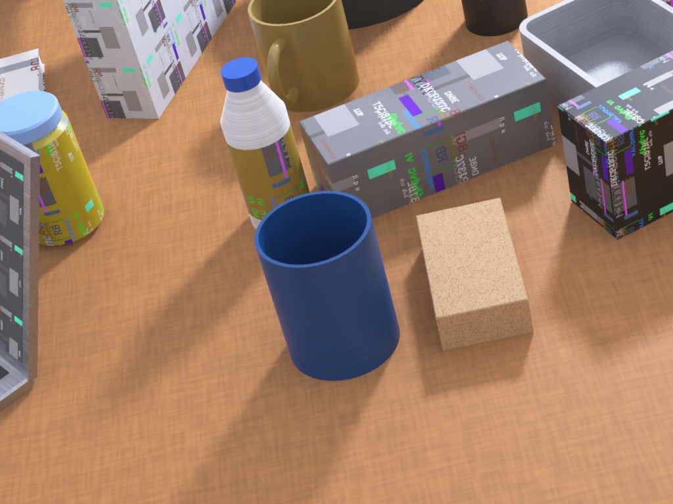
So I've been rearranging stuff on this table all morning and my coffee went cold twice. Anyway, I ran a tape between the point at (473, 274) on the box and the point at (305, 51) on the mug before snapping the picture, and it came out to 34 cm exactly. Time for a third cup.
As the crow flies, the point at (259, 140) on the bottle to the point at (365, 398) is 24.3 cm.
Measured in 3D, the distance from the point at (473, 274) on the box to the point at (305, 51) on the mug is 34 cm.
